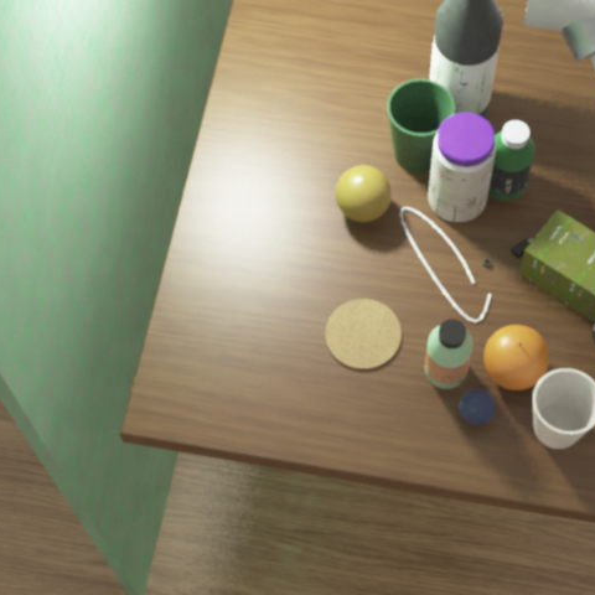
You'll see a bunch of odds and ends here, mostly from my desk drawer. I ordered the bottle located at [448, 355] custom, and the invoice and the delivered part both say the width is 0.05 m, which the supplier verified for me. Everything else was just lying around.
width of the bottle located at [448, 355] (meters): 0.05
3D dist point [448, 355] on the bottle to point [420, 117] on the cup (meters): 0.36
